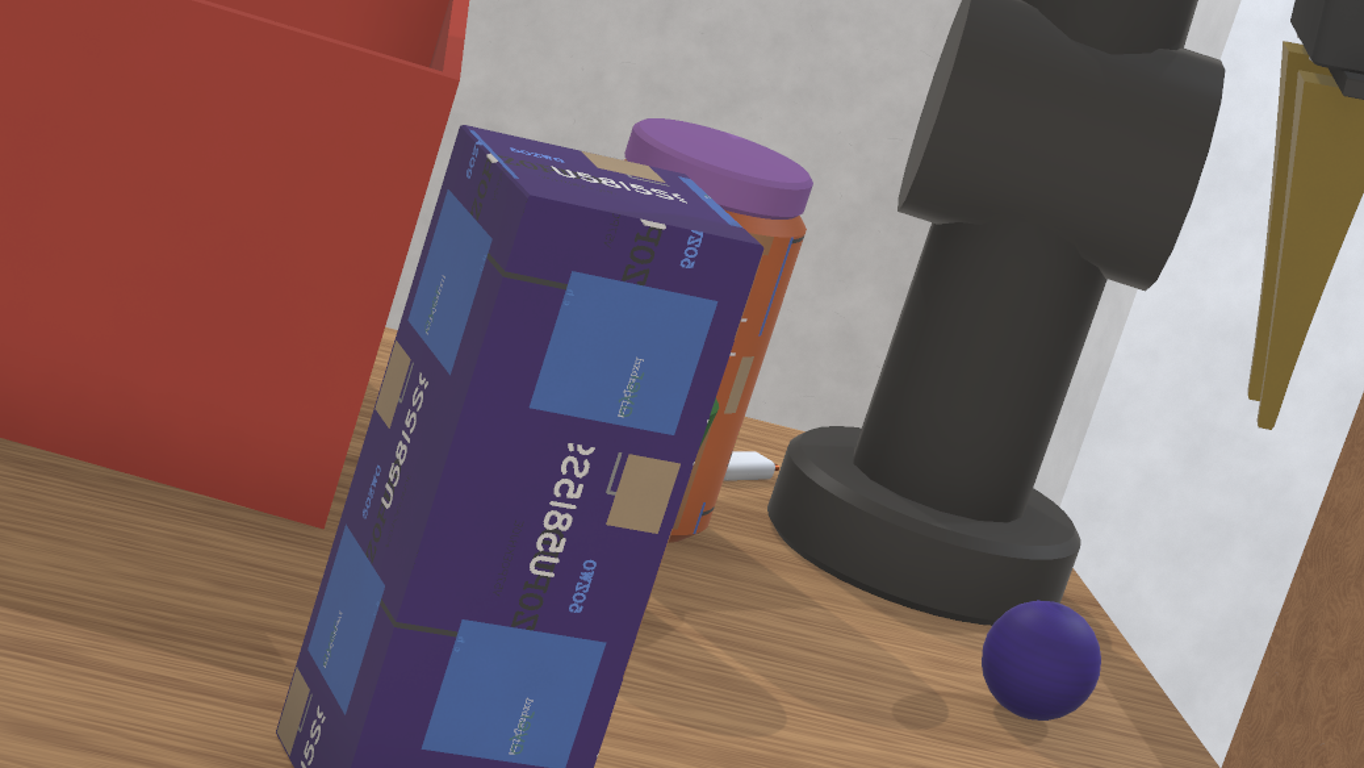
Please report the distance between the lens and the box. 1.021 m
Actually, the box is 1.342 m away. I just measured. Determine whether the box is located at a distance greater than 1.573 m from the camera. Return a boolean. false
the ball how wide 0.056 m
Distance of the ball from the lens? 1.715 m
